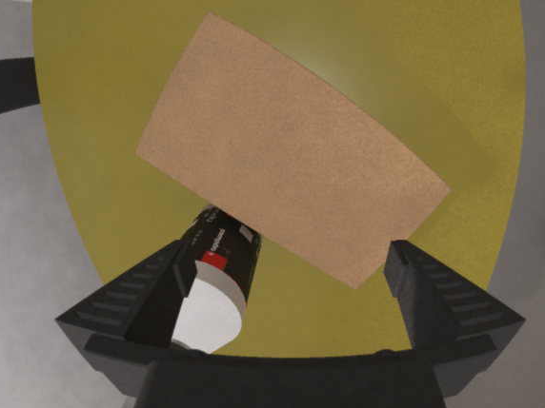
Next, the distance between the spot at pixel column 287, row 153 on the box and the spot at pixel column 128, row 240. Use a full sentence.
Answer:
From the spot at pixel column 287, row 153 on the box to the spot at pixel column 128, row 240 it is 21.3 cm.
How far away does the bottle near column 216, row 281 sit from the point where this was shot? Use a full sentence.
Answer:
The bottle near column 216, row 281 sits 15.6 cm from the camera.
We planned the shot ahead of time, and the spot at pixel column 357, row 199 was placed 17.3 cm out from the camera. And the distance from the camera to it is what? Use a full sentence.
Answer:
Measured from the camera, the spot at pixel column 357, row 199 is 17.3 cm away.
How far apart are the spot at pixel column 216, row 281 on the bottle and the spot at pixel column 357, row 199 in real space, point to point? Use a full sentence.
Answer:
The direct distance between the spot at pixel column 216, row 281 on the bottle and the spot at pixel column 357, row 199 works out to 10.1 cm.
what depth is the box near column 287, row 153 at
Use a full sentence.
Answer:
The box near column 287, row 153 has a depth from the camera of 16.6 cm.
